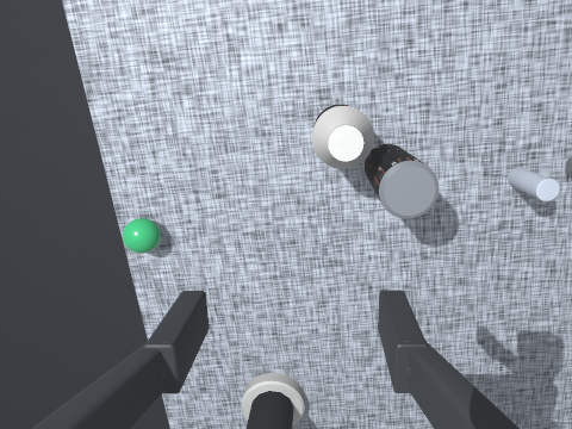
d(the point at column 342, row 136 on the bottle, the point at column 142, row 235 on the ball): 10.9 in
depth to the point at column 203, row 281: 21 in
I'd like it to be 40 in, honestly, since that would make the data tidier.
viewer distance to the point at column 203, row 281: 21 in
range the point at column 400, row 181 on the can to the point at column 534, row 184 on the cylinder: 6.9 in
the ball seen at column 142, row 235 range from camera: 18.8 in
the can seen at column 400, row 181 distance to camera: 13.3 in
